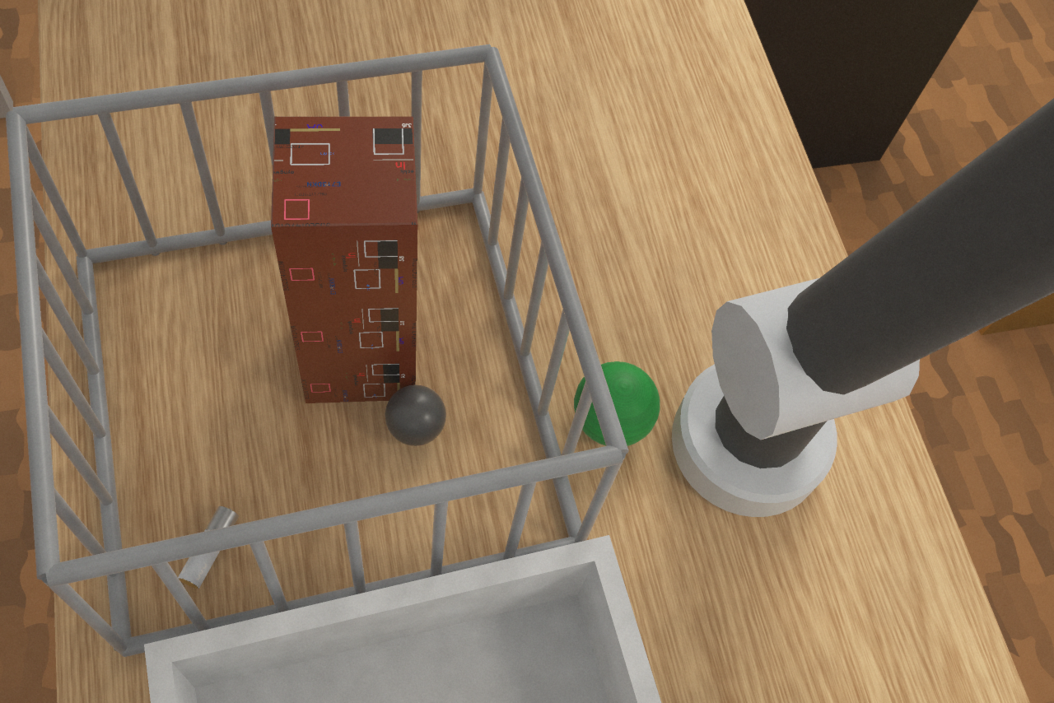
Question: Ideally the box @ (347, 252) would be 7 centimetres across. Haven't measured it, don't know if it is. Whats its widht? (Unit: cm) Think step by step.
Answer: Distance from the camera ≈ 58.0 cm
Edge pixels: (278, 260), (417, 259)
Size in pixels = √((417 − 278)² + (260 − 259)²) = 139 px
Focal length ≈ 1100 px
True size = distance from the camera × size in pixels ÷ focal length = 58.0 × 139 ÷ 1100 = 7.3 cm
